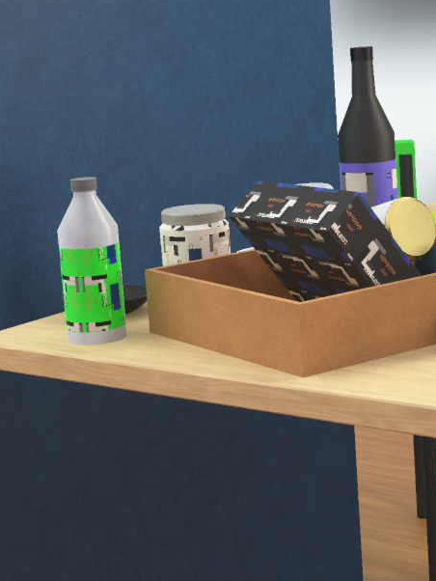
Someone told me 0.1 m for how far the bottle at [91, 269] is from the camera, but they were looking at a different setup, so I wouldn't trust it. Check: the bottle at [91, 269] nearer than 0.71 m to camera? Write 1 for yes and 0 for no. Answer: 0
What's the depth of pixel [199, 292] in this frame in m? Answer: Around 1.6 m
